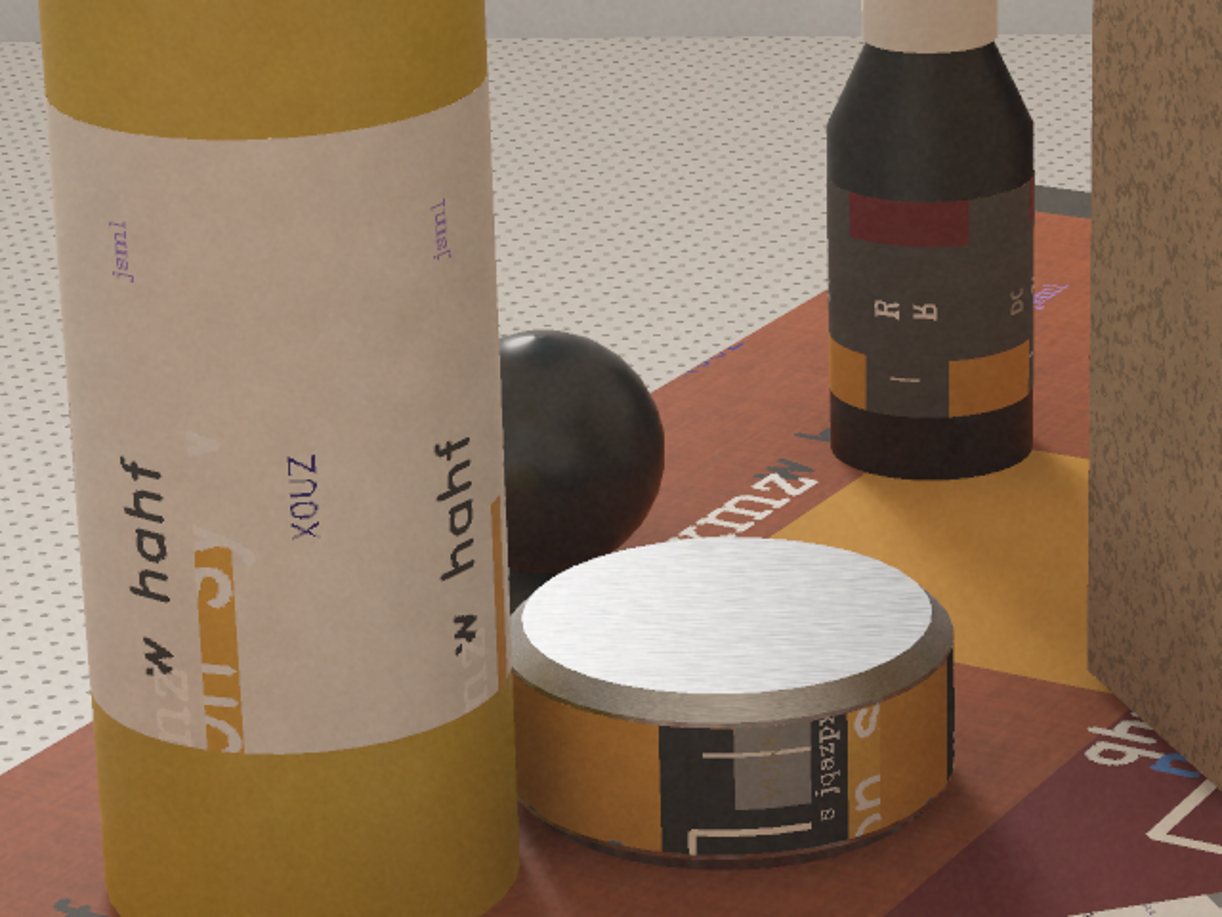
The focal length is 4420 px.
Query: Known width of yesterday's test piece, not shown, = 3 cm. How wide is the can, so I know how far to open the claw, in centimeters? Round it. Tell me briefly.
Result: Probably around 8 cm.
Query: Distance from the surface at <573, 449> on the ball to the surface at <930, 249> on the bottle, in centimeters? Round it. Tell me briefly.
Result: roughly 11 cm
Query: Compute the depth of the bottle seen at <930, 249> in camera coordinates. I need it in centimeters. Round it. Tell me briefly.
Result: Maybe 97 cm.
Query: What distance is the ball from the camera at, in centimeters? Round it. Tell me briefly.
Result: Roughly 92 cm.
